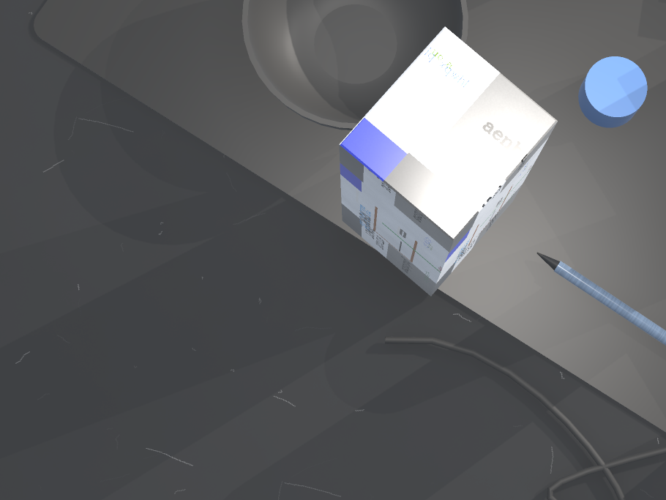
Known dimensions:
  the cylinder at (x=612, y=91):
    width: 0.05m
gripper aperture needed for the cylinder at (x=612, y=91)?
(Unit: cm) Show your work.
Actual size ≈ 5.0 cm (as stated)
No estimate is needed, so the answer is 5.0 cm.
